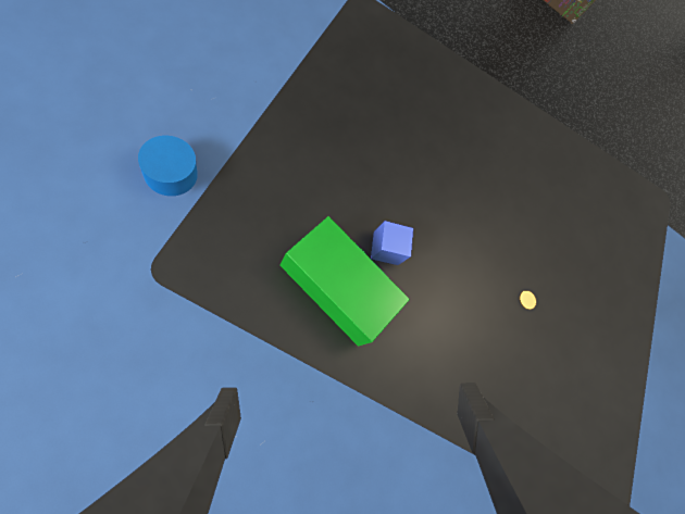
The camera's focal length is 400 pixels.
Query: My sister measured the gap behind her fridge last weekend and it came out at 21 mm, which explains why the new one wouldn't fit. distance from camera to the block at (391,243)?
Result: 383 mm
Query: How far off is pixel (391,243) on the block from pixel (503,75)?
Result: 1646 mm
